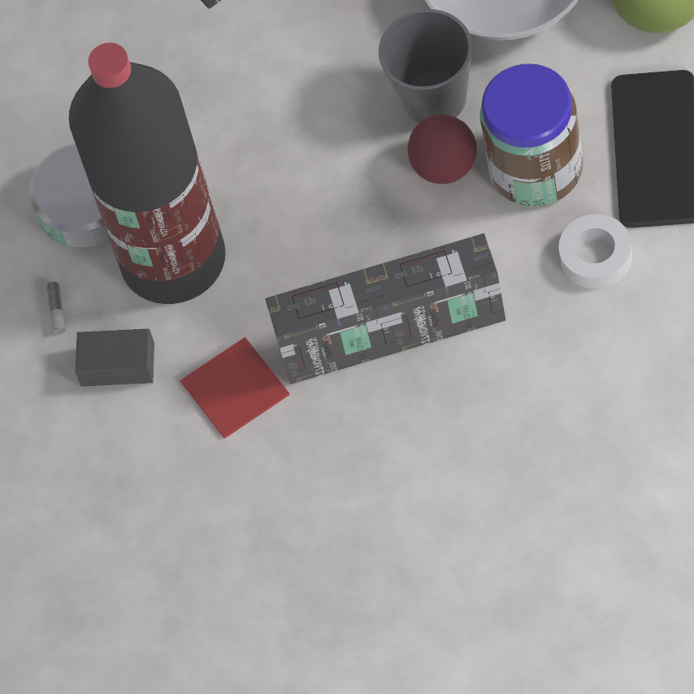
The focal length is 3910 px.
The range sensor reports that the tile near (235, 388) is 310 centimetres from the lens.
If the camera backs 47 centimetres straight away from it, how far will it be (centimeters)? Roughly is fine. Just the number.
357
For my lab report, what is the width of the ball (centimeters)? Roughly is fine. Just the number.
5
